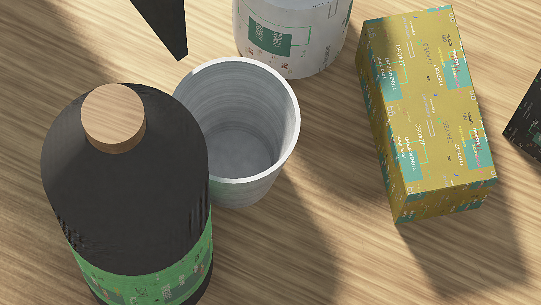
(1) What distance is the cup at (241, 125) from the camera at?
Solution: 98 cm
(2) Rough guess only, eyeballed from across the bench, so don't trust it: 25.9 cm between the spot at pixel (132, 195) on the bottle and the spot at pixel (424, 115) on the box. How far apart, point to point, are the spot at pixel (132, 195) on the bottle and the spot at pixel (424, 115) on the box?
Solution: 27.8 cm
